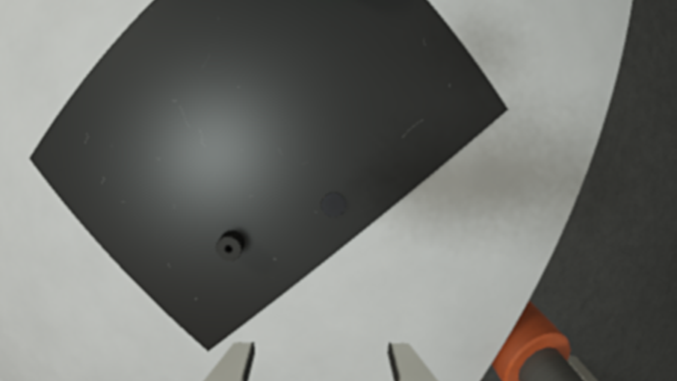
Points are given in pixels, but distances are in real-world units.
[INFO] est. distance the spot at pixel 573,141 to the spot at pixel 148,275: 43 cm
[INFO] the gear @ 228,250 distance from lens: 31 cm
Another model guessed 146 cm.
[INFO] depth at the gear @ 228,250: 31 cm
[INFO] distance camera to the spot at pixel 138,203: 30 cm
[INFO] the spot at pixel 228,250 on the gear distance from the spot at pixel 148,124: 13 cm
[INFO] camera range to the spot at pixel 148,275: 32 cm
